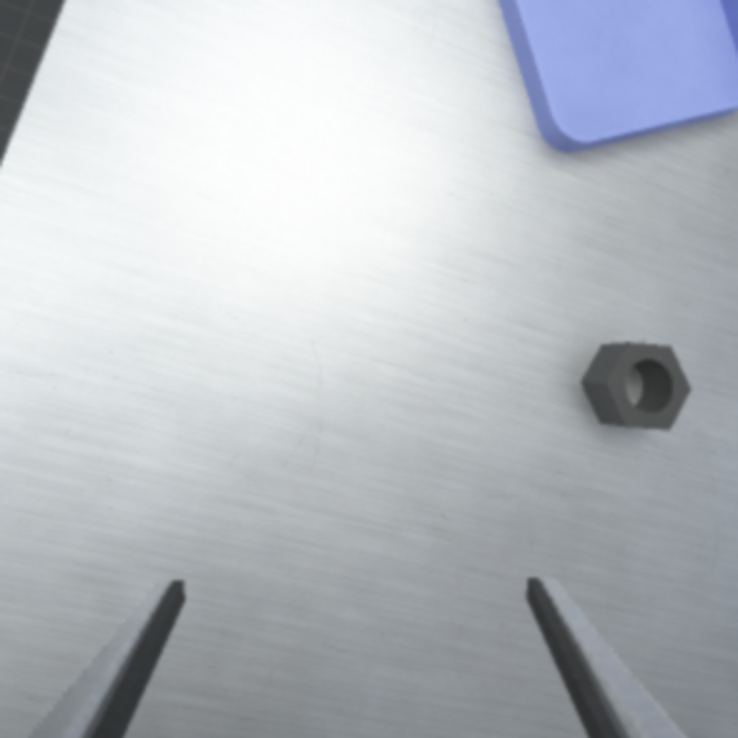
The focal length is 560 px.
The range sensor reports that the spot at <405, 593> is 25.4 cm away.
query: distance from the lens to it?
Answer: 25.4 cm
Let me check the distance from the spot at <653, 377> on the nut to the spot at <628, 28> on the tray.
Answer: 18 cm
